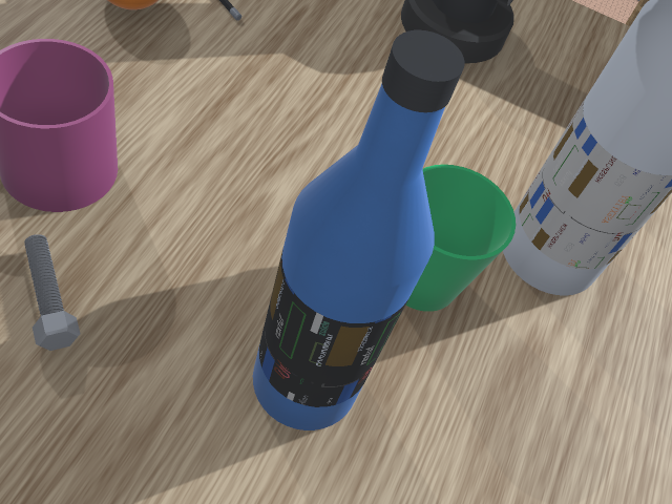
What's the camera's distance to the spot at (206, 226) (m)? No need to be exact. I'd say 0.61m.
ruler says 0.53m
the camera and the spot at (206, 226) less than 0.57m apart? Yep
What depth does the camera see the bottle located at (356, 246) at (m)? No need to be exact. 0.32m.
